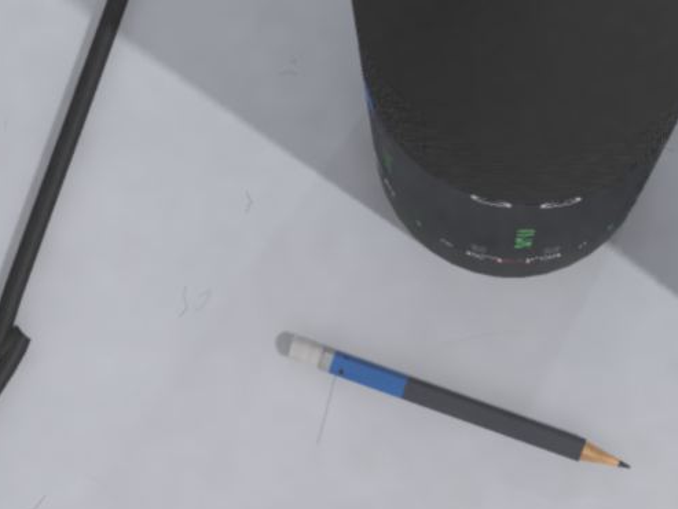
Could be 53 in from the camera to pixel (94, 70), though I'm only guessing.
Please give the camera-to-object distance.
The depth is 31.4 in.
